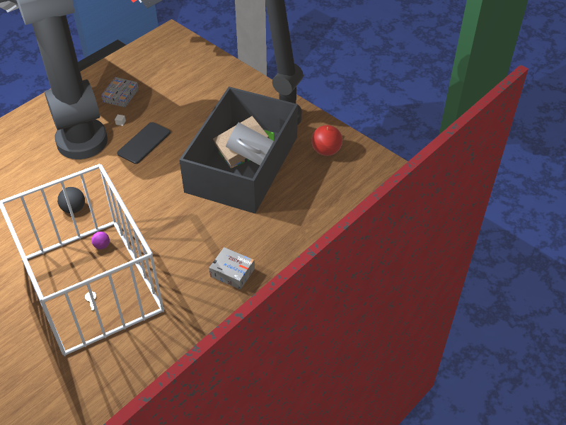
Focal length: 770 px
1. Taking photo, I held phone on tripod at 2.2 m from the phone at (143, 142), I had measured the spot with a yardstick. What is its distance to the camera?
2.2 m
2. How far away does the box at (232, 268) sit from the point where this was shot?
1.87 m
